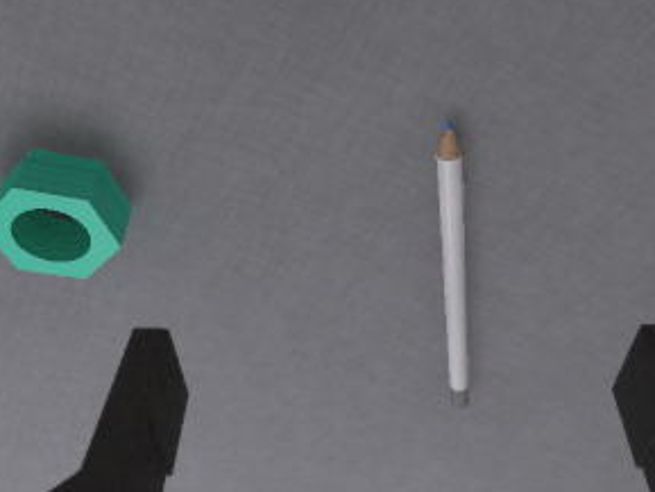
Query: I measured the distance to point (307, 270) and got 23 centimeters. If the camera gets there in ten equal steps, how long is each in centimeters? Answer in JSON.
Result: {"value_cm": 2.3}
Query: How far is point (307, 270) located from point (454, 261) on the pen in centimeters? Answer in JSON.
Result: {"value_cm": 4.9}
